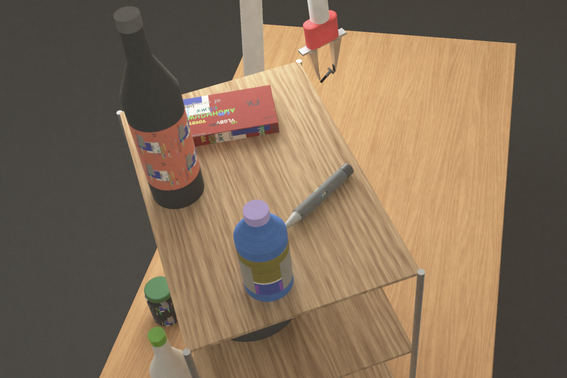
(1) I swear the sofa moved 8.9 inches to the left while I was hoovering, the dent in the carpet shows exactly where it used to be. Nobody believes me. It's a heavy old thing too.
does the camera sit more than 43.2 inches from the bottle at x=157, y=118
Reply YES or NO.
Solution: NO
